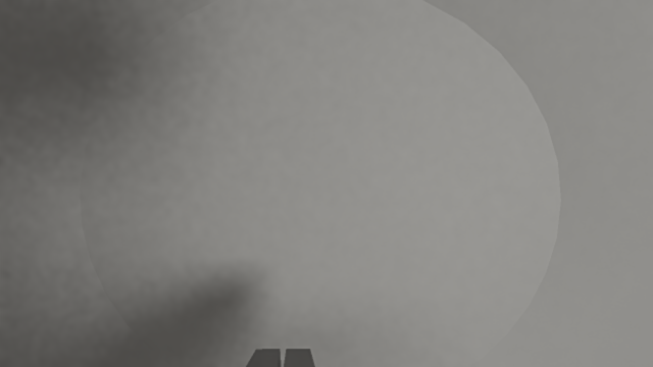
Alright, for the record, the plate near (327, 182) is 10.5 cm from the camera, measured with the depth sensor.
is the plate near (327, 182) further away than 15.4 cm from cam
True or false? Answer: False.
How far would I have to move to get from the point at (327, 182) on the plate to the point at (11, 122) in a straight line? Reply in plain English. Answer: The segment joining the point at (327, 182) on the plate and the point at (11, 122) has a length of 5.7 cm.
